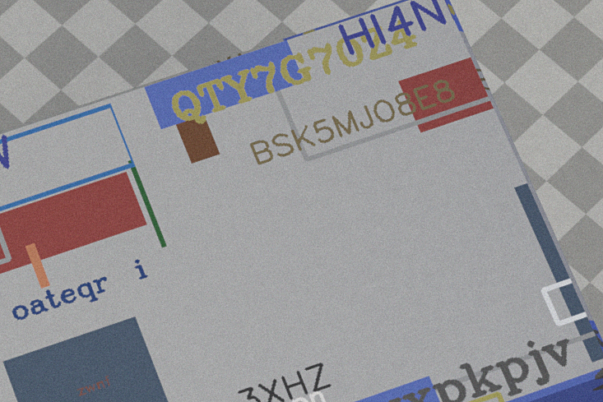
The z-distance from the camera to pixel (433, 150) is 46.7 centimeters.
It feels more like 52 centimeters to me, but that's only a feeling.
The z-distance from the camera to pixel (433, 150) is 46.7 centimeters.
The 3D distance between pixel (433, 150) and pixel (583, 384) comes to 4 centimeters.
